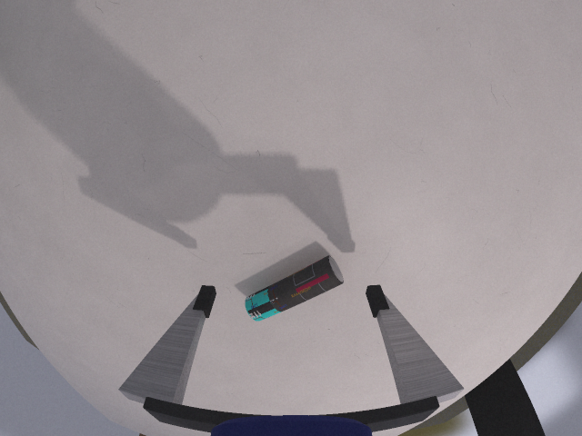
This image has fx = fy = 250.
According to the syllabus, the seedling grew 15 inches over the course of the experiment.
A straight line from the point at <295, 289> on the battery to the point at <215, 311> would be 3.4 inches long.
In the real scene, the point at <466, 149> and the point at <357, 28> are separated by 3.9 inches, point to point.
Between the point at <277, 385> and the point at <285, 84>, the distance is 12.4 inches.
